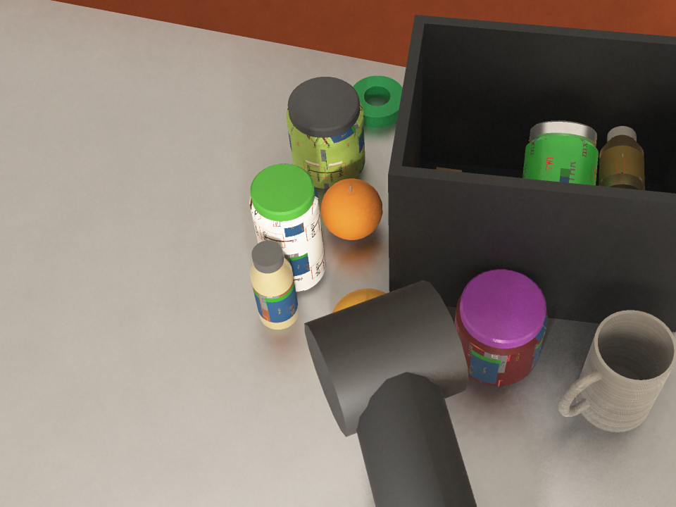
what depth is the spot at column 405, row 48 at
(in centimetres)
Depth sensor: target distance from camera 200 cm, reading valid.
200
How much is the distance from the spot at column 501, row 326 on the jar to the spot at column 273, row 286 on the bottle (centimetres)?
28
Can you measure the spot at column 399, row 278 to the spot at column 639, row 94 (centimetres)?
38
